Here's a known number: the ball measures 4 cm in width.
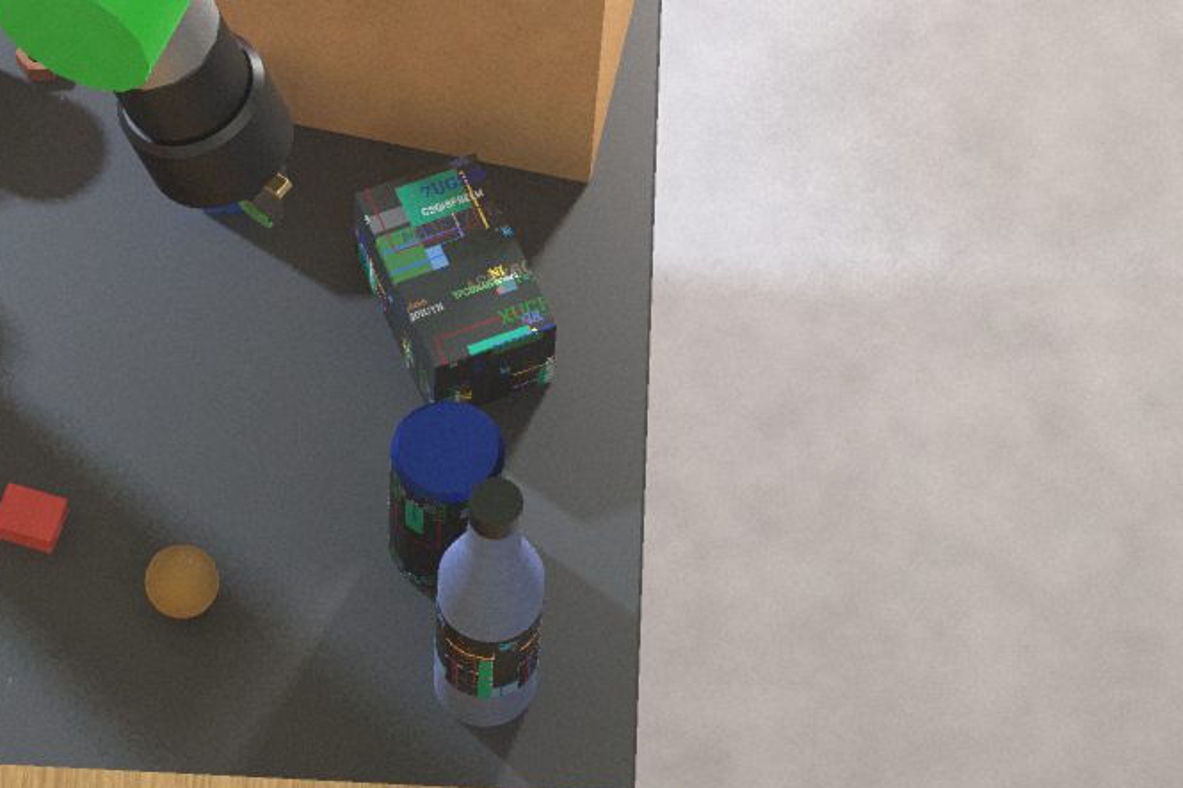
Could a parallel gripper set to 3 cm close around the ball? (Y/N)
N.

